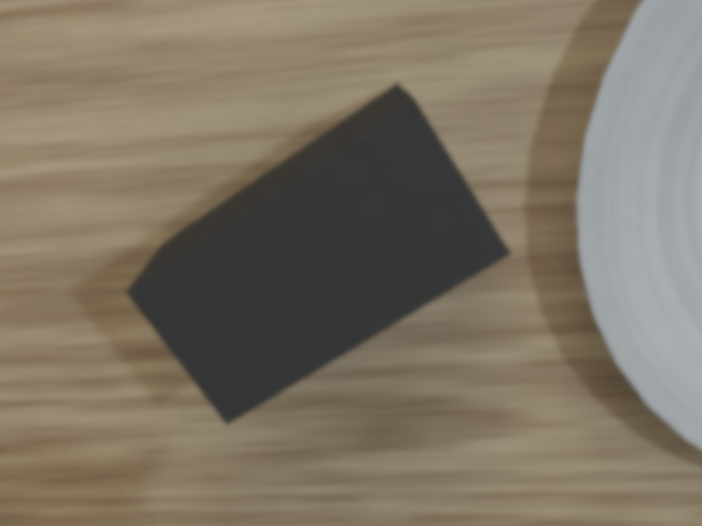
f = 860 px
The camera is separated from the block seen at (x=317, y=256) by 23.1 cm.
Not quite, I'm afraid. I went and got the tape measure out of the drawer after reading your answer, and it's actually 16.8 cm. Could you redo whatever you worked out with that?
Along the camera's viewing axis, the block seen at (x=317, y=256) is 16.8 cm out.
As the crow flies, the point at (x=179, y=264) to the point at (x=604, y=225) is 9.4 cm.
